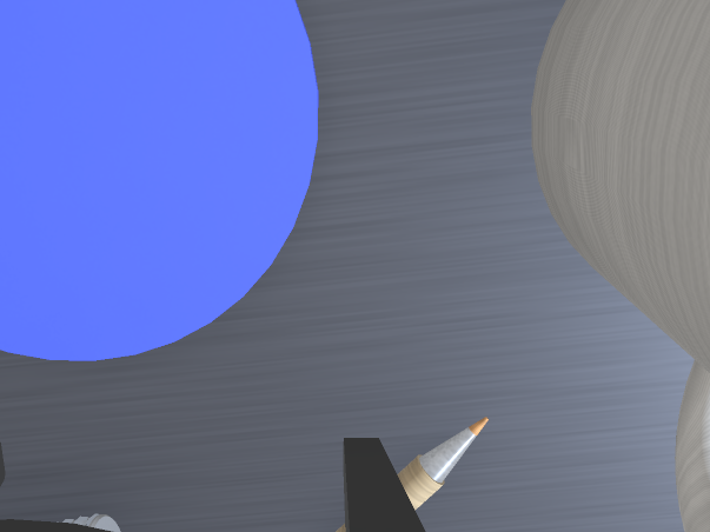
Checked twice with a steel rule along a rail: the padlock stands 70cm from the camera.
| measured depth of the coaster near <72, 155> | 14.1cm |
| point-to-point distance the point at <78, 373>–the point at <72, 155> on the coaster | 4.8cm |
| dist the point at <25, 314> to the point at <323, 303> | 6.1cm |
